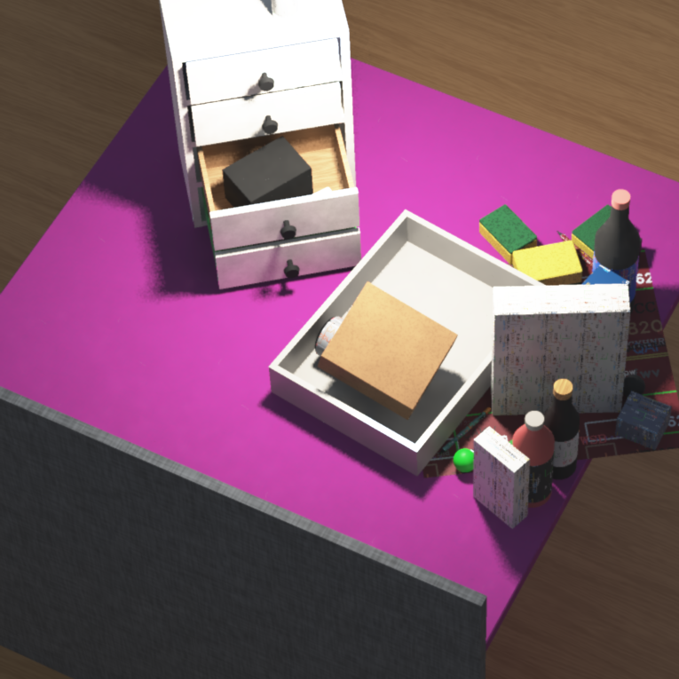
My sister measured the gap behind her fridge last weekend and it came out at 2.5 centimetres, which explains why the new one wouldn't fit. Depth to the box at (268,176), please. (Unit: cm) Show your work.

Physical size ~ 14.6 cm
Edges: (222, 178), (307, 163)
Size in the image = sqrt((307 - 222)**2 + (178 - 163)**2) = 86 px
Focal length ~ 2680 px
Distance from the camera = focal length * physical size / size in the image = 2680 * 14.6 / 86 = 455.0 cm
